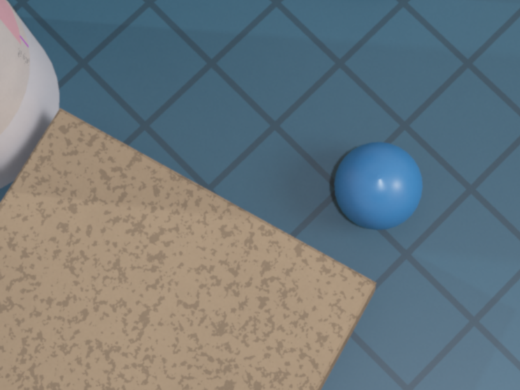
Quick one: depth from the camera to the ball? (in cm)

37.7 centimetres

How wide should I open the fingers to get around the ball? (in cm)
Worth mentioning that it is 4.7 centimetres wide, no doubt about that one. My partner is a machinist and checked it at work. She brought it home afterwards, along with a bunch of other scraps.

4.7 centimetres

